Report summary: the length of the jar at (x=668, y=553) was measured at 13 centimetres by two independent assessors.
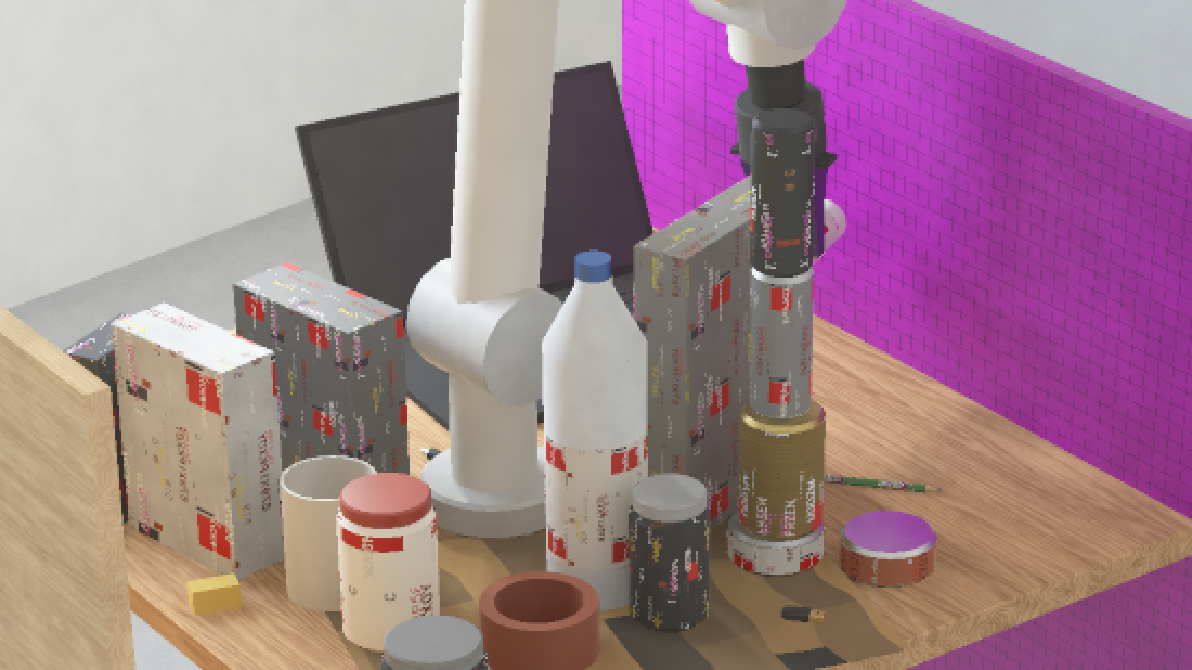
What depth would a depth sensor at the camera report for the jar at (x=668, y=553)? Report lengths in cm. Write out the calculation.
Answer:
Real size = 13.0 cm (from the question)
Edges: (669, 473), (669, 632)
Size in pixels = 632 - 473 = 159 px
Focal length ≈ 3400 px
Depth = focal length · real size / size in pixels = 3400 · 13.0 / 159 = 278.0 cm
